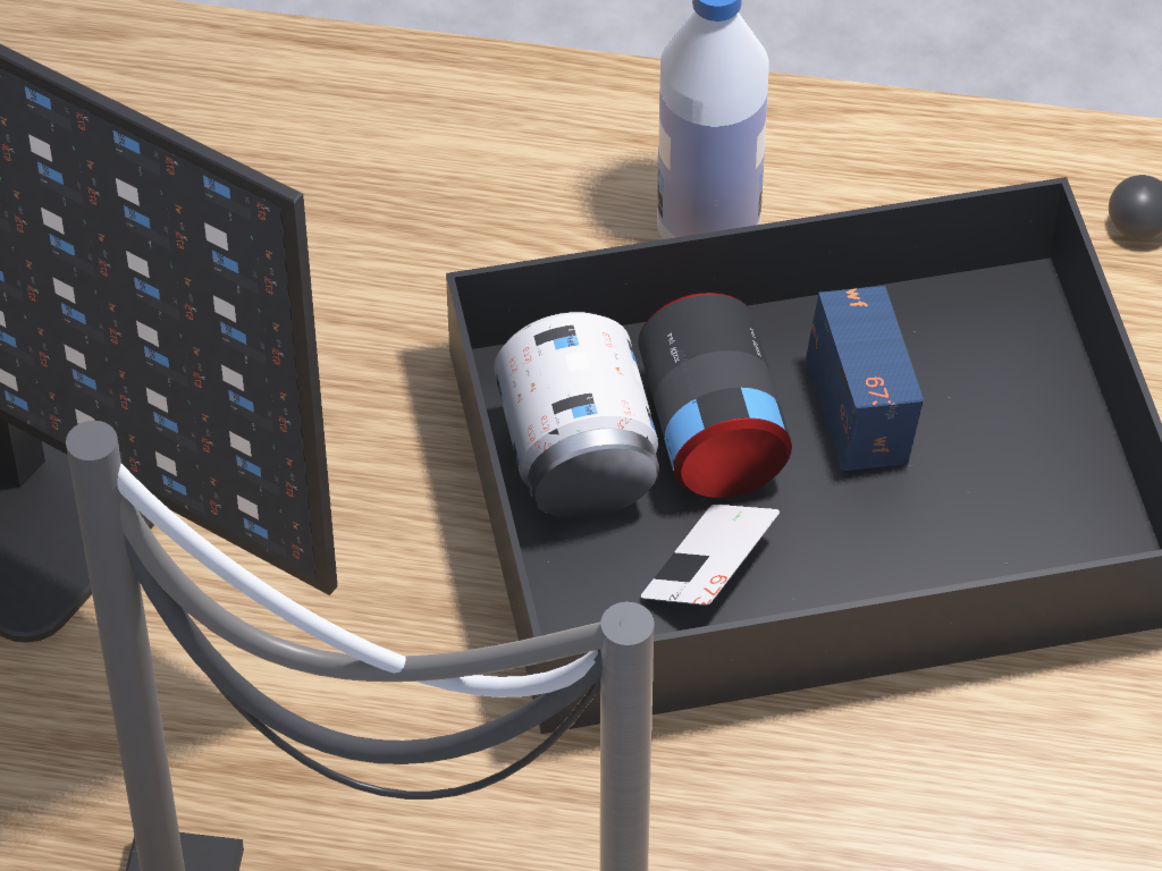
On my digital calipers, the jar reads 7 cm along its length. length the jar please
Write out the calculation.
Real size = 7.0 cm (as stated)
No estimate is needed, so the answer is 7.0 cm.
